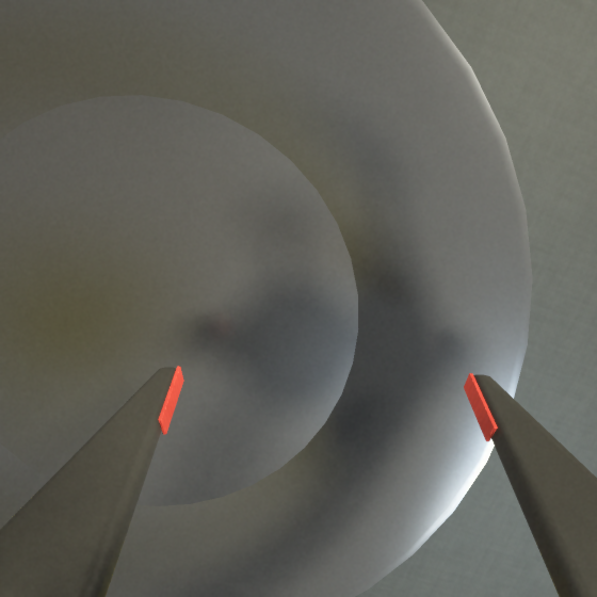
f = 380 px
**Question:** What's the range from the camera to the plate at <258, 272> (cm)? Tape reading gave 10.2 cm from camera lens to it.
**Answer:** The answer is 10.2 cm.

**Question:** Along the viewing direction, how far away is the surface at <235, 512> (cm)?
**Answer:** It's 11.5 cm away.

